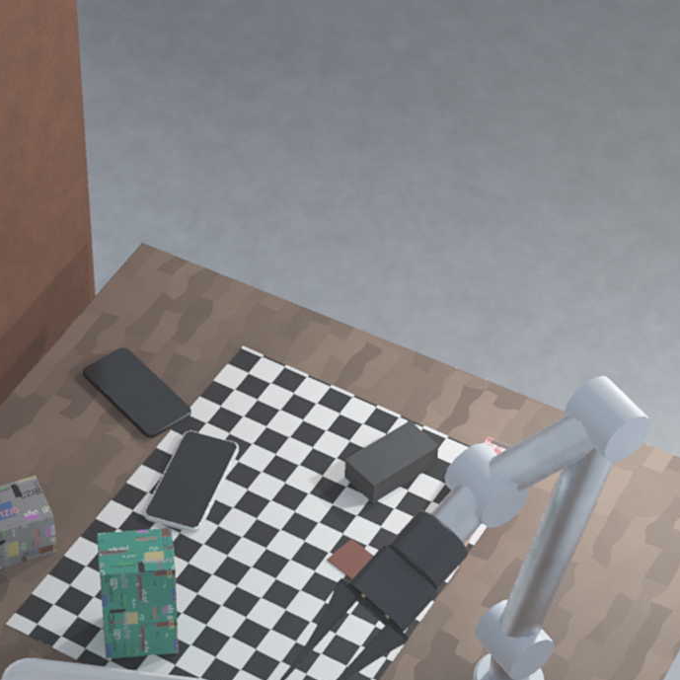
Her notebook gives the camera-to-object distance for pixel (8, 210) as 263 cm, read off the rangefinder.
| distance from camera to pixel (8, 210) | 263 cm |
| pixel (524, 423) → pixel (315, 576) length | 32 cm |
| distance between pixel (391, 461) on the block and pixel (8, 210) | 52 cm |
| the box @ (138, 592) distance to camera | 229 cm |
